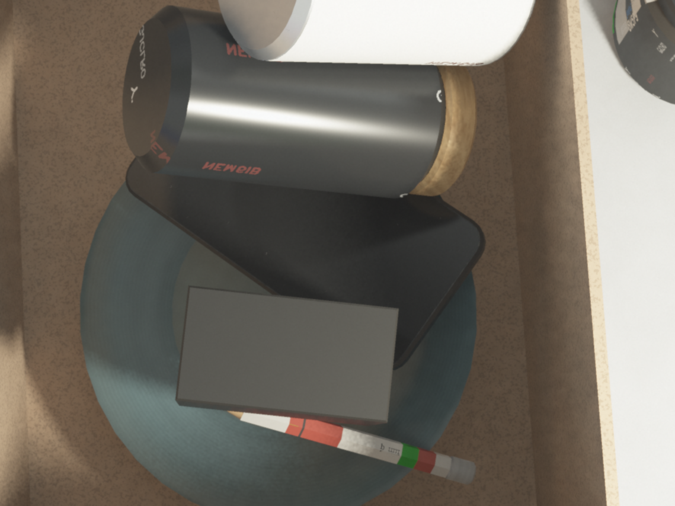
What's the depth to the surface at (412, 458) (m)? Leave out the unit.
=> 0.76
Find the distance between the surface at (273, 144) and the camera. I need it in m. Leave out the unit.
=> 0.677
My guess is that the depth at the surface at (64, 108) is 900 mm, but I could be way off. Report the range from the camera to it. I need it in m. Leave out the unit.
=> 0.874
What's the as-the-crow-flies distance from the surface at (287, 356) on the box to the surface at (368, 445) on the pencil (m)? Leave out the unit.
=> 0.109
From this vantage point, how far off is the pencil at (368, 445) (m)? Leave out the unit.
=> 0.755
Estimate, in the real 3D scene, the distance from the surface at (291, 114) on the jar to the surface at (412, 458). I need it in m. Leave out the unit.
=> 0.176
